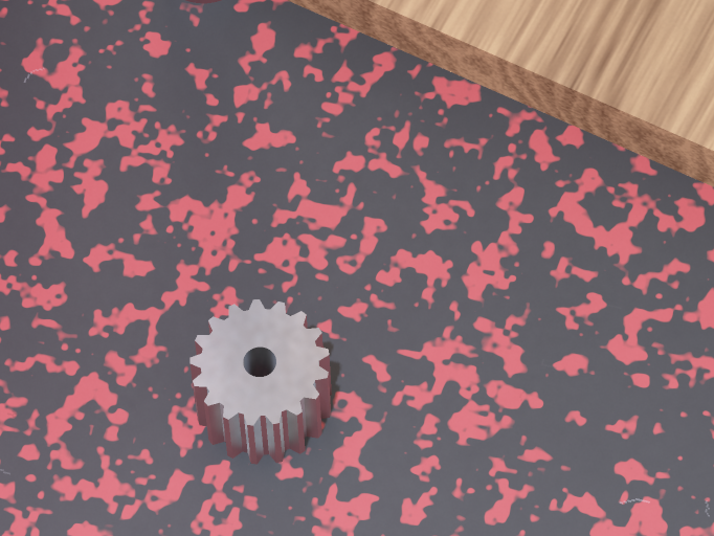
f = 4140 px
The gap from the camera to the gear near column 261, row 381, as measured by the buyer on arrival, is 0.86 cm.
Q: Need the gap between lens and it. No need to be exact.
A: About 0.86 m, going by the photo. Is 0.86 cm a typo?
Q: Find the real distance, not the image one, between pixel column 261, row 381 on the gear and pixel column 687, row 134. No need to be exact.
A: 0.11 m
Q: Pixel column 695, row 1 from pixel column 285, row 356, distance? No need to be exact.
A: 0.12 m
